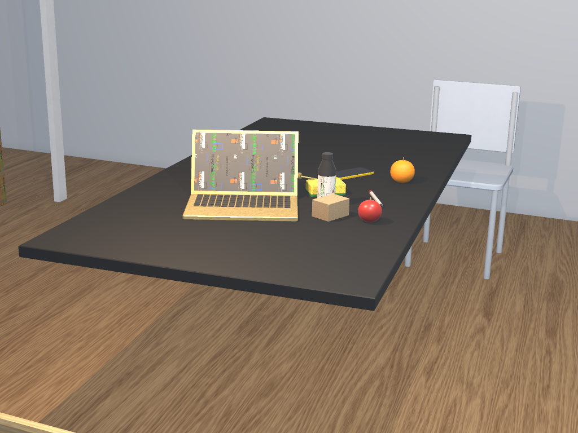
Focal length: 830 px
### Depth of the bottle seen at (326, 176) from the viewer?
around 2.27 metres

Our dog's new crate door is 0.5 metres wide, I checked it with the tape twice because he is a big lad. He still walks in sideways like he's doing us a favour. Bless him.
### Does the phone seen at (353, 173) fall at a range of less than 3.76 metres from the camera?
yes

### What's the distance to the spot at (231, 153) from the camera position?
around 2.36 metres

